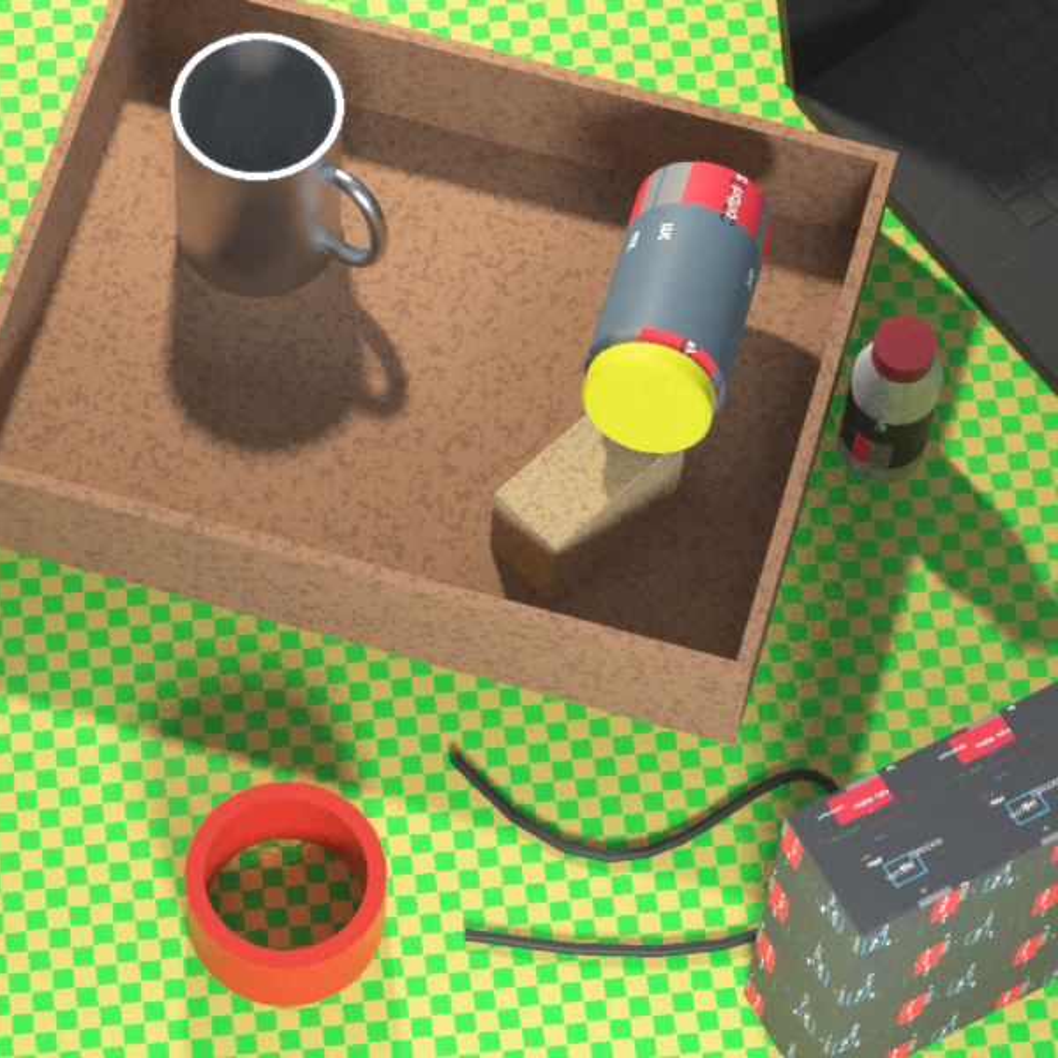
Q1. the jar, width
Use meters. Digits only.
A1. 0.07

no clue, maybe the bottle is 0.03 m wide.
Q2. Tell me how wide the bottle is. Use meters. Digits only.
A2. 0.04

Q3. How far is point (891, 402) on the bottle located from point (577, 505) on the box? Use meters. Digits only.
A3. 0.16

